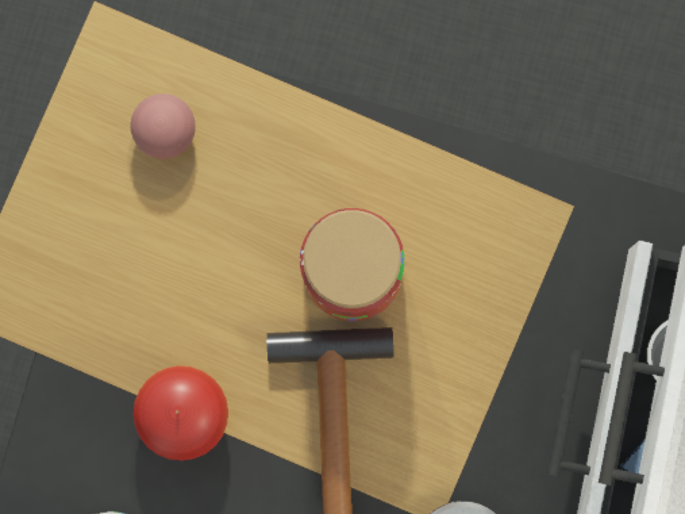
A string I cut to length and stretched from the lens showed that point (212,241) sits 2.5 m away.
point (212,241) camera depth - 2.5 m
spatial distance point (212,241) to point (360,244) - 0.22 m
